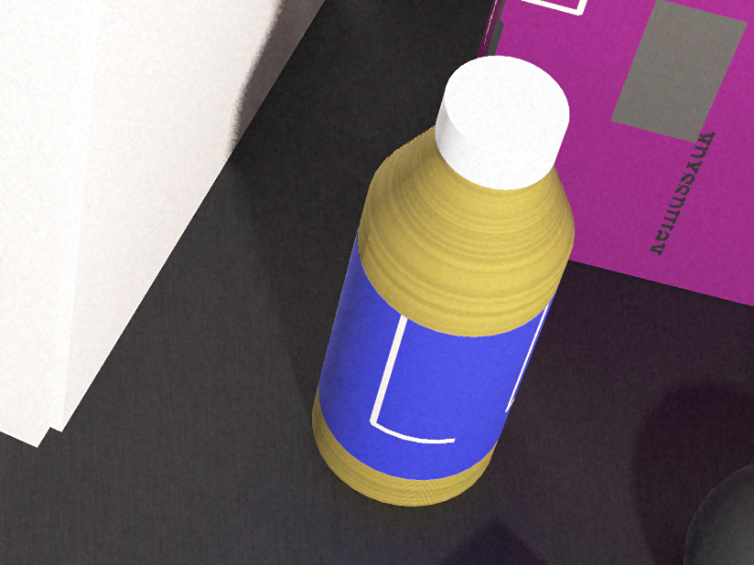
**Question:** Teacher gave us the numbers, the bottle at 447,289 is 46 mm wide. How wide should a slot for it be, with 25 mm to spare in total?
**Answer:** 71 mm

